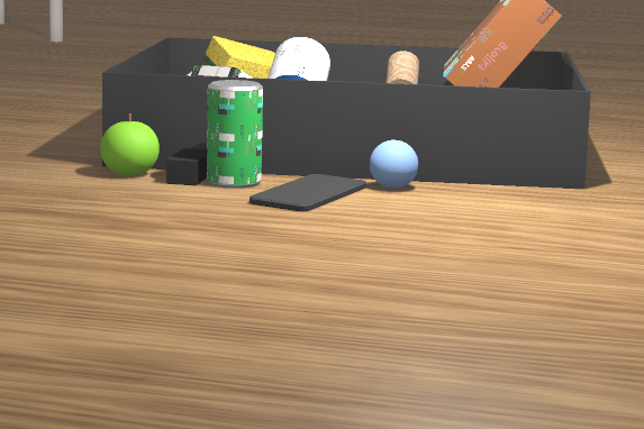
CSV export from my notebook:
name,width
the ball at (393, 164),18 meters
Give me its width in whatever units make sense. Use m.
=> I think there's been a mix-up: it looks like 0.06 meters, not 18 meters.
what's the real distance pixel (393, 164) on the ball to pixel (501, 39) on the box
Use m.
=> 0.28 meters
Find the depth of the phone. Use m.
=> 1.66 meters
